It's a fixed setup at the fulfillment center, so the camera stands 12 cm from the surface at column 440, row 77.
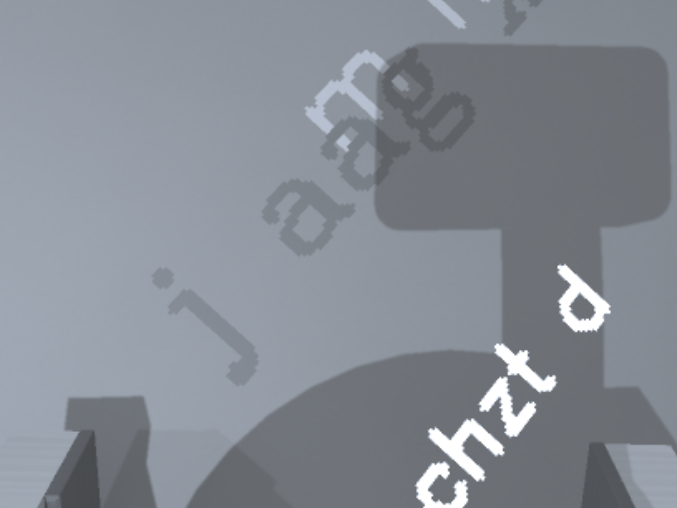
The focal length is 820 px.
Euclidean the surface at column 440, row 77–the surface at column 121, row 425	6.6 cm.
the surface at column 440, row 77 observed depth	12 cm.
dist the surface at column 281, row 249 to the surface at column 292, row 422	2.3 cm.
